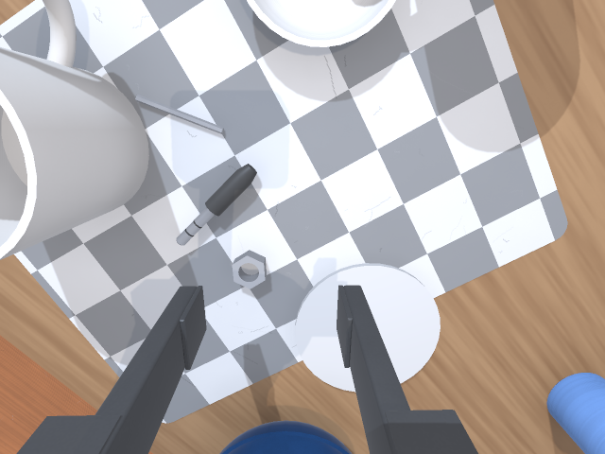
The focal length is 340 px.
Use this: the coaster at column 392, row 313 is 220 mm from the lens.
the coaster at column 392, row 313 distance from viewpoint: 220 mm.
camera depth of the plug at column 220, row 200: 190 mm.
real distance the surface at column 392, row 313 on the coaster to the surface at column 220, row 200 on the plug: 131 mm.
